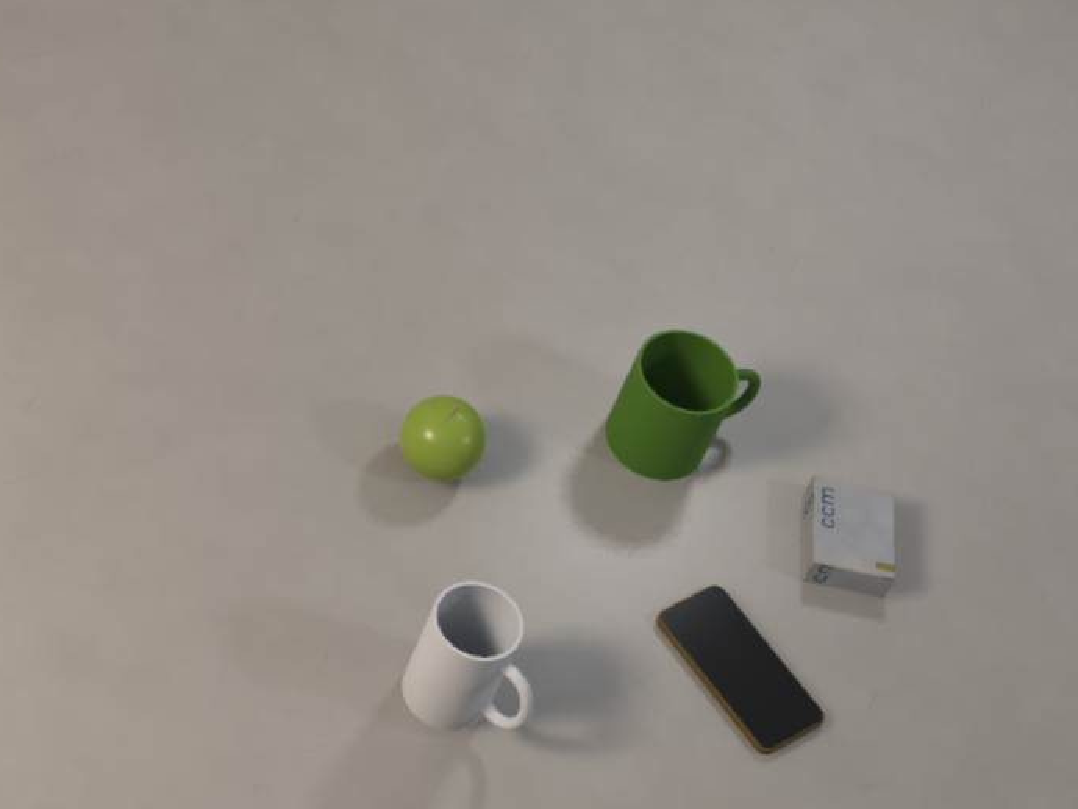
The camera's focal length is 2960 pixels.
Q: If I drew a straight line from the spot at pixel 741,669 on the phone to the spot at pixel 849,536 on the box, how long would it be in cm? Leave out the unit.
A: 16
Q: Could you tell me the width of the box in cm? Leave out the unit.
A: 7
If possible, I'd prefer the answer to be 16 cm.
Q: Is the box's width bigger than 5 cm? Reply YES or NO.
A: YES
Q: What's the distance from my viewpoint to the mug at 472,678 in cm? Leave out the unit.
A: 218
